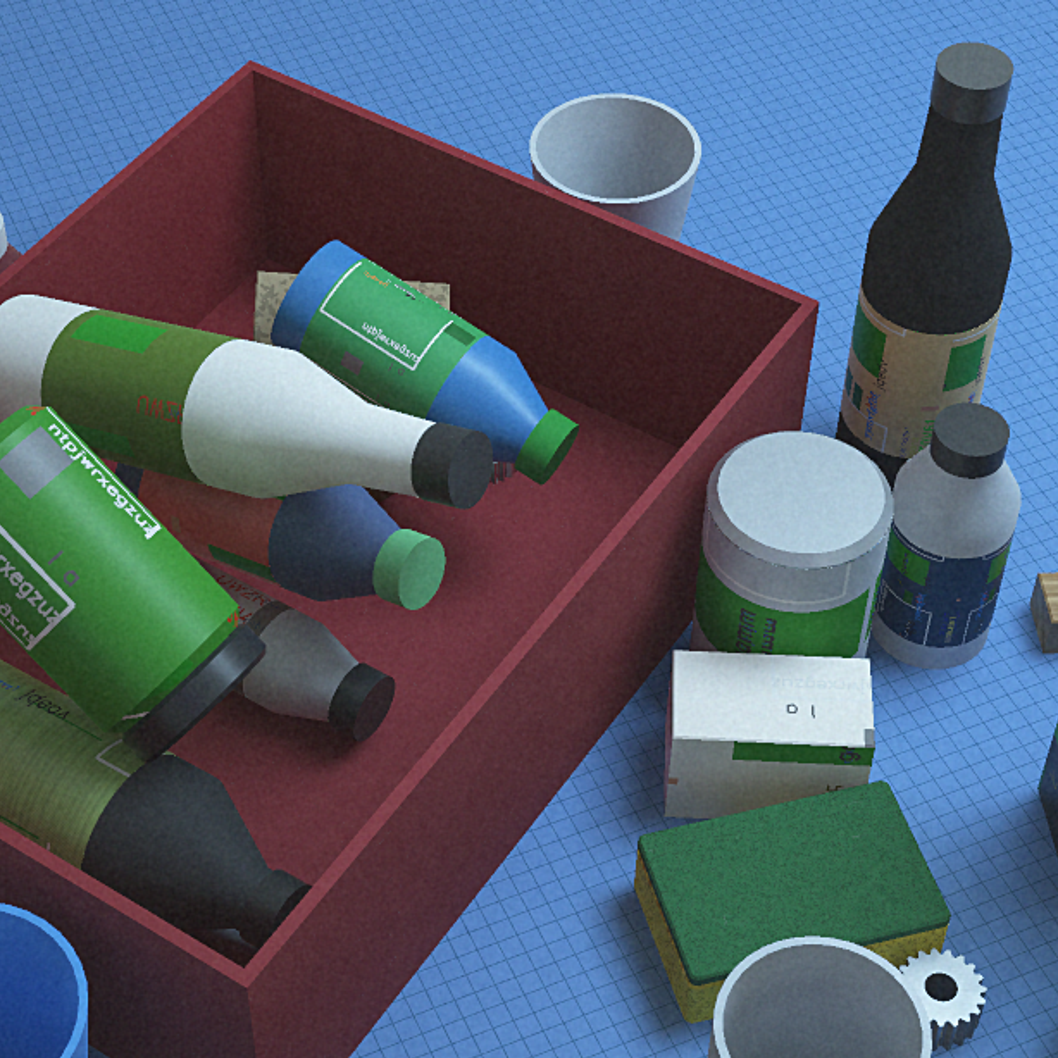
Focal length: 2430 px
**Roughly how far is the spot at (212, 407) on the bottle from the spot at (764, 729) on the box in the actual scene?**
0.25 m

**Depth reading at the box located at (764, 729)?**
0.956 m

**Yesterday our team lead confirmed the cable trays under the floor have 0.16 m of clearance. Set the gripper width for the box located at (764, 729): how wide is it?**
0.082 m

